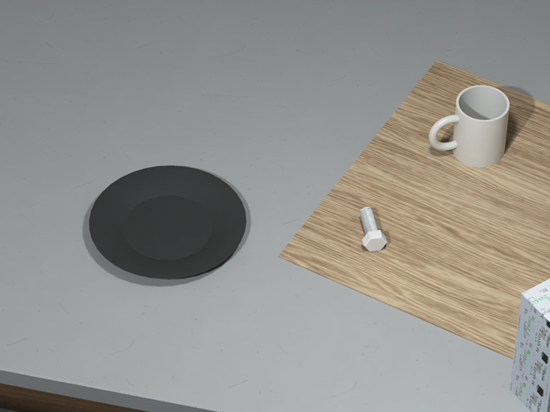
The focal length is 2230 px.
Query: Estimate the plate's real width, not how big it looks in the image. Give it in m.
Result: approximately 0.19m
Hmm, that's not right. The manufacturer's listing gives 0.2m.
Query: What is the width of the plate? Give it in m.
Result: 0.2m
